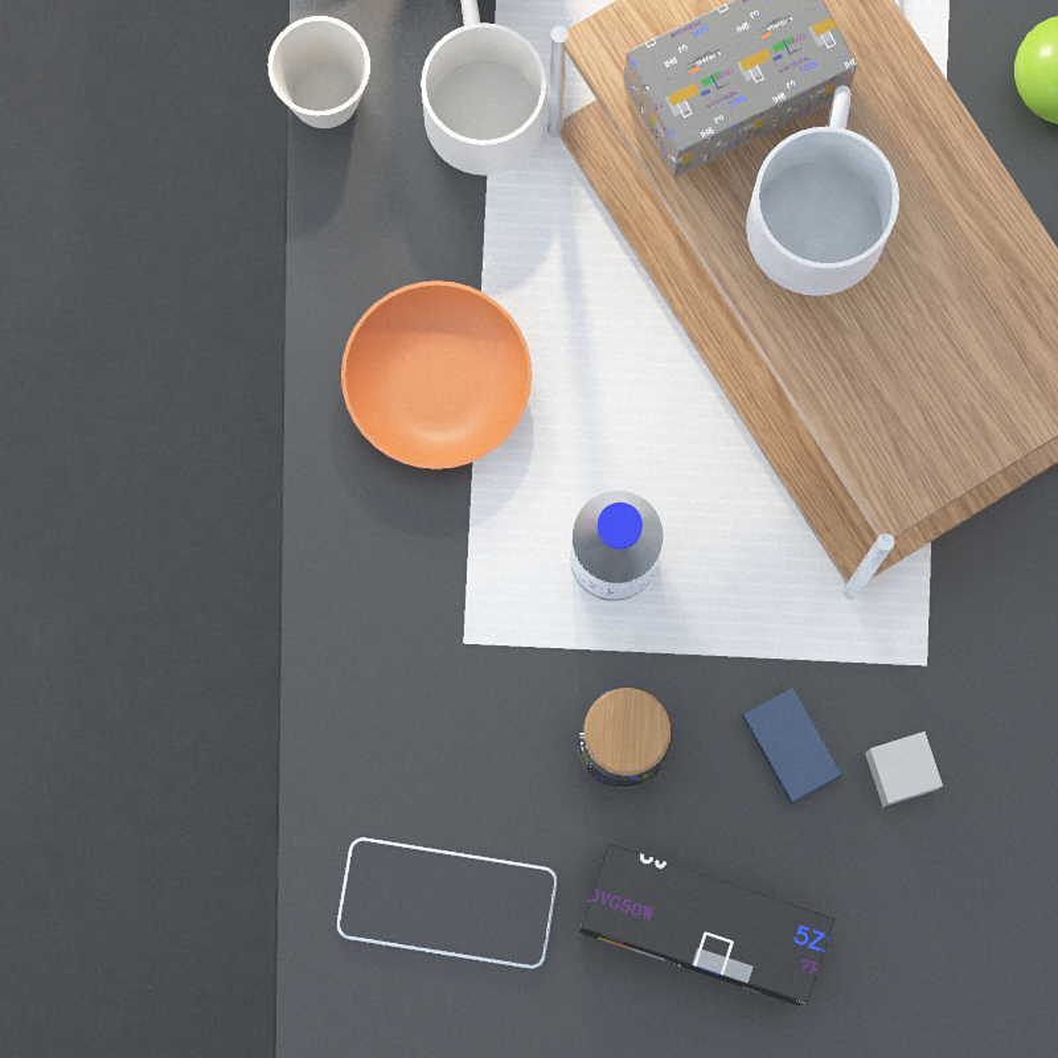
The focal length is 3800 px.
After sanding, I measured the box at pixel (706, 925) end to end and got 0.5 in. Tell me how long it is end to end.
Roughly 0.5 feet. The 0.5 in figure must have the wrong number or unit.
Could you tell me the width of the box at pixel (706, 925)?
0.2 feet
